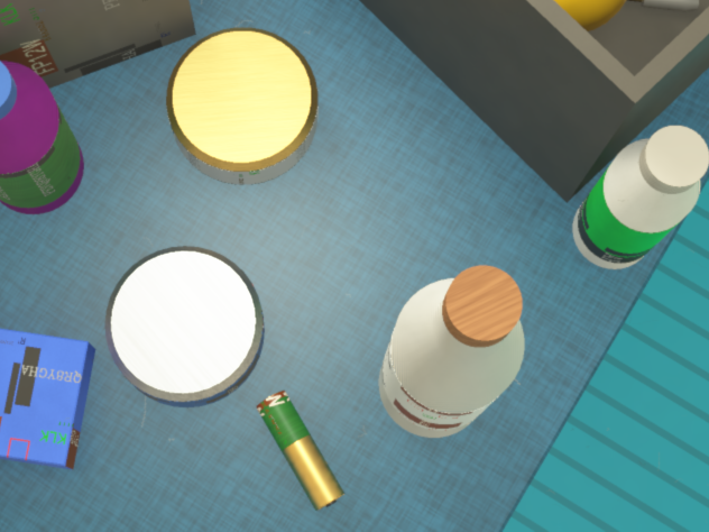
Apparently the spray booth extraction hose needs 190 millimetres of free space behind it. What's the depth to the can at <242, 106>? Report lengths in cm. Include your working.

Actual span ≈ 8.4 cm
Edges: (166, 106), (318, 106)
Apparent span = 318 - 166 = 152 px
Focal length ≈ 1380 px
Distance = focal length · actual span / apparent span = 1380 · 8.4 / 152 = 76.3 cm
